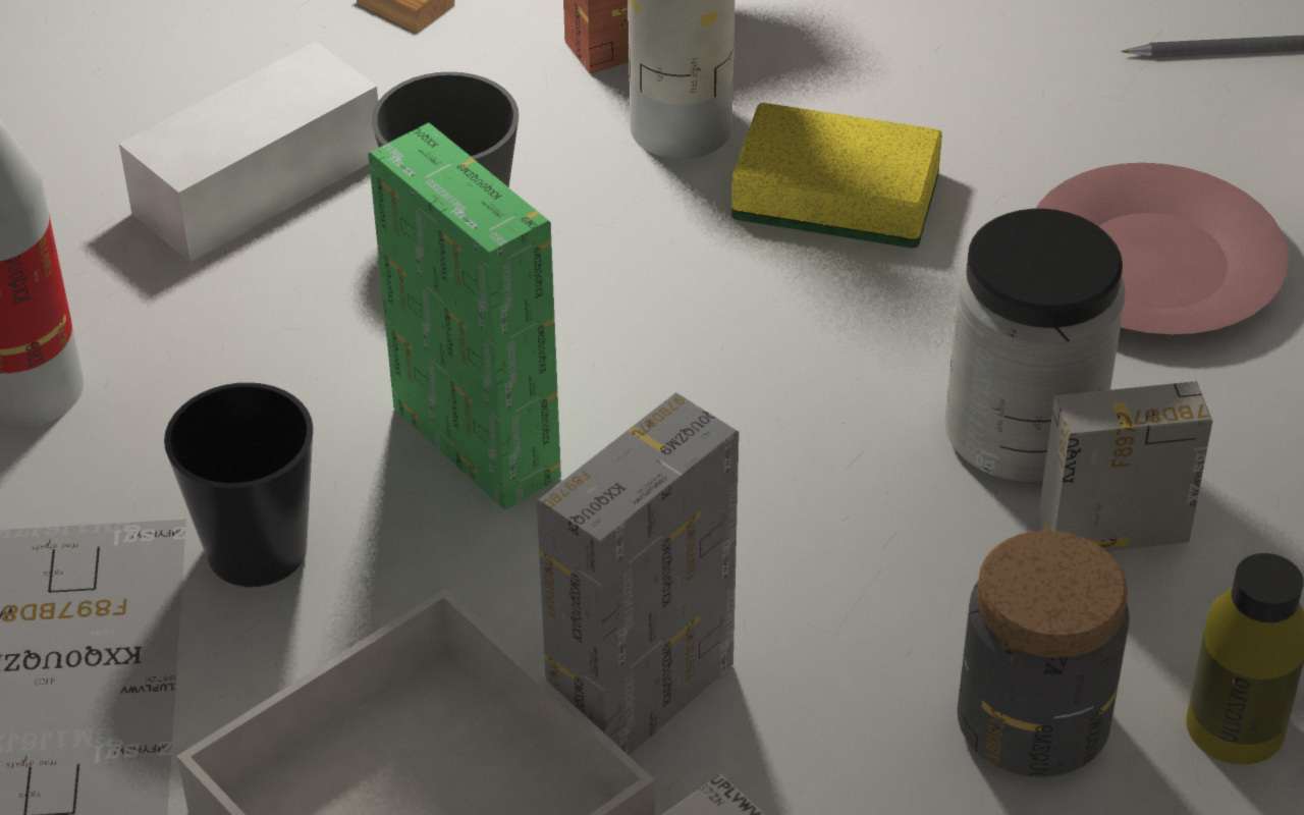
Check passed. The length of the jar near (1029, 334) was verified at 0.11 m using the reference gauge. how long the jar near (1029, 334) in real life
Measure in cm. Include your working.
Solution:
Real size ≈ 11.0 cm, as given
So the length is 11.0 cm.
